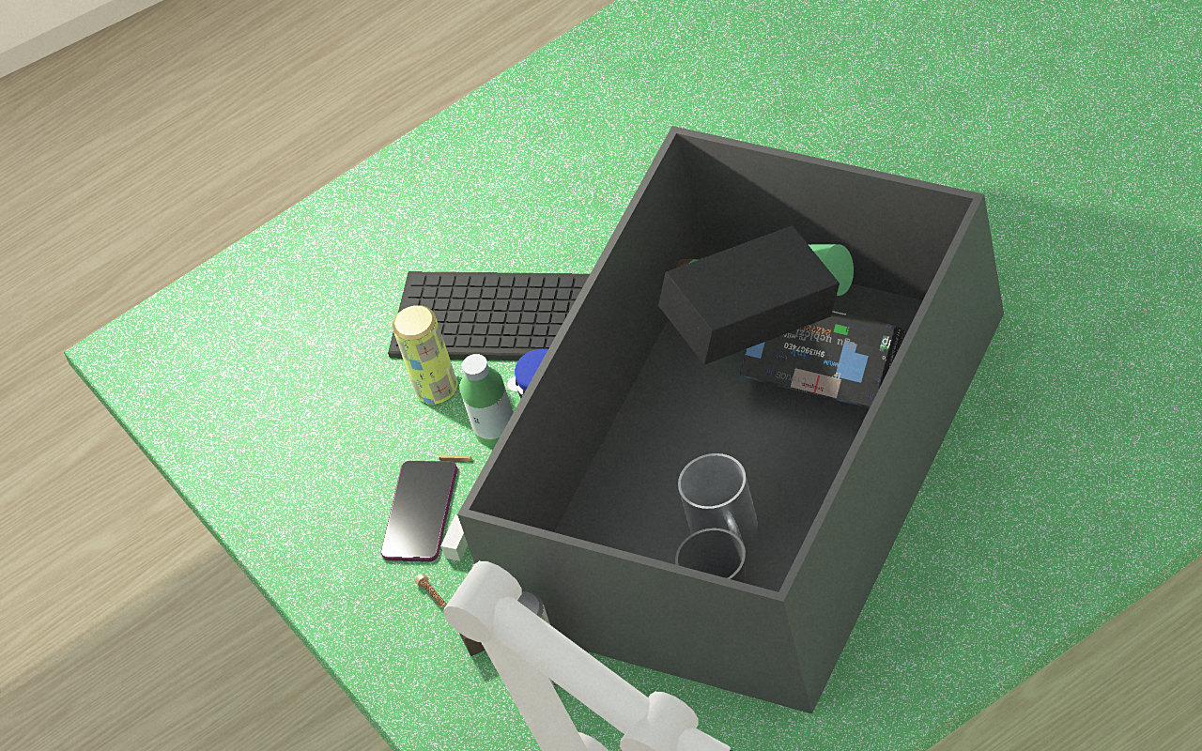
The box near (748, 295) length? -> 19 cm
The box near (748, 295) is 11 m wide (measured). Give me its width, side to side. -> I think there's been a mix-up: it looks like 11 cm, not 11 m.
